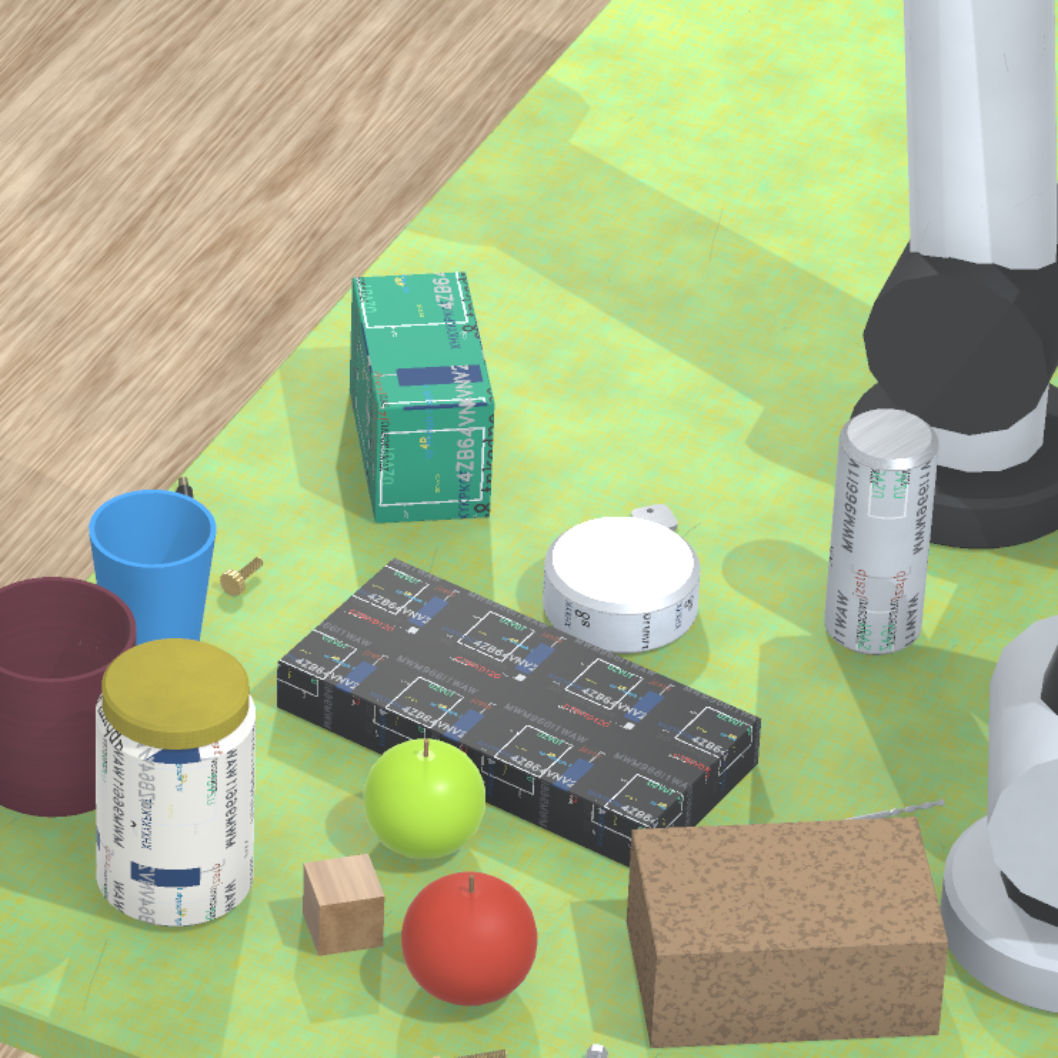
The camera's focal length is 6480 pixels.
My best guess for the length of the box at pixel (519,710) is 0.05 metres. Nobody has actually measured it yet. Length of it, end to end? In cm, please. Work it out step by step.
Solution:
Distance ≈ 345.3 cm
Opposite edges: (316, 626), (717, 802)
Apparent size = √((717 - 316)² + (802 - 626)²) = 438 px
Real size = distance × apparent size / focal length = 345.3 × 438 / 6480 = 23.3 cm
